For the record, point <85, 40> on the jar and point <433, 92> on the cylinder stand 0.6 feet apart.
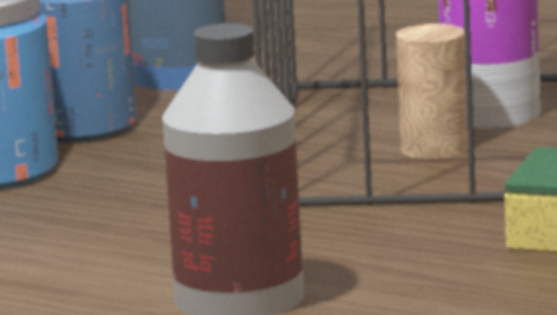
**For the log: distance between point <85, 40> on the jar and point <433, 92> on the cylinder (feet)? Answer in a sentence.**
Taking depth into account, point <85, 40> on the jar and point <433, 92> on the cylinder are 0.6 feet apart.

